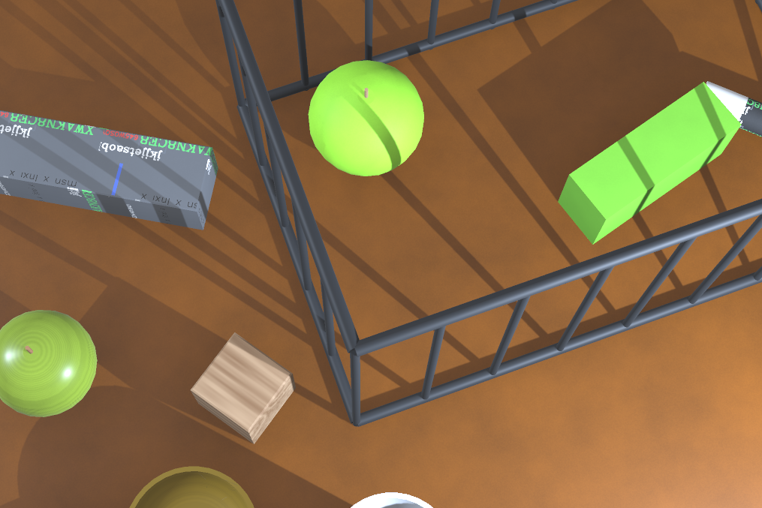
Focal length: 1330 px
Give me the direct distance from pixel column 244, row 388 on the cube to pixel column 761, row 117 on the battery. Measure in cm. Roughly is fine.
About 39 cm.
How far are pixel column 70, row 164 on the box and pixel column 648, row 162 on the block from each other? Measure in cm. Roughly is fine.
About 37 cm.
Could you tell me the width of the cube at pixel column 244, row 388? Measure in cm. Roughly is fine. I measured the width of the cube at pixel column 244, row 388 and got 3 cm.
3 cm.
